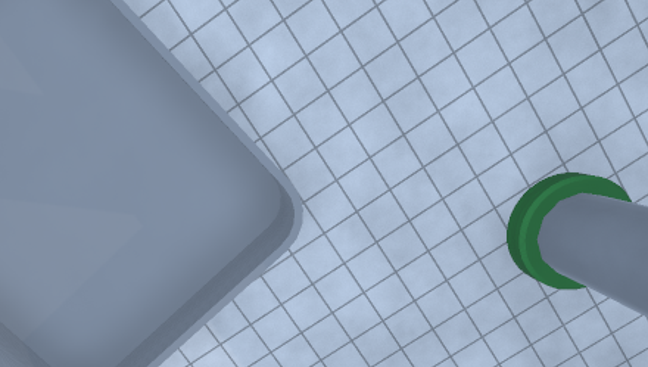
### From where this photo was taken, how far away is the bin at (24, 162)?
364 millimeters

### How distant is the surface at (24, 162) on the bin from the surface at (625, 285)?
404 millimeters

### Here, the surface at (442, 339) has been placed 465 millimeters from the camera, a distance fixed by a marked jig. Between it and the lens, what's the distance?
465 millimeters

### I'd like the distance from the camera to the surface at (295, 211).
356 millimeters

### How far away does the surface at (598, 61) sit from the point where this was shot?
457 millimeters

